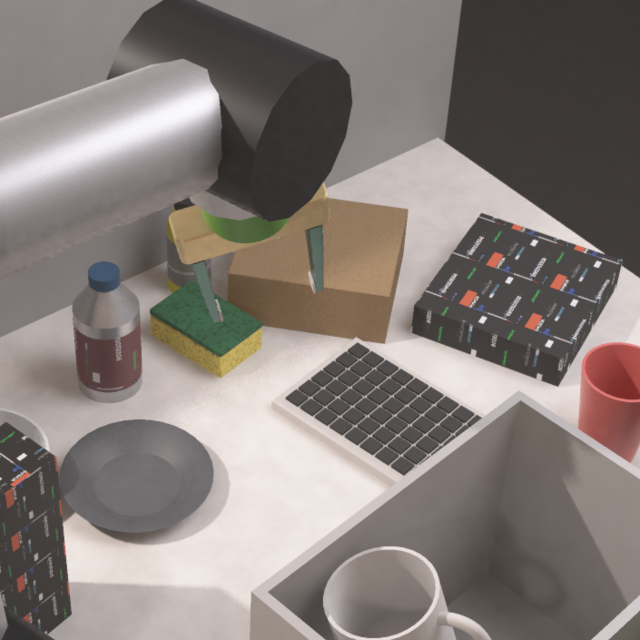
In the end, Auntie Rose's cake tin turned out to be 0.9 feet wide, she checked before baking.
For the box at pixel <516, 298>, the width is 0.6 feet.
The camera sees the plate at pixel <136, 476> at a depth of 4.8 feet.
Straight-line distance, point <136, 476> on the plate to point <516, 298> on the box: 1.5 feet.
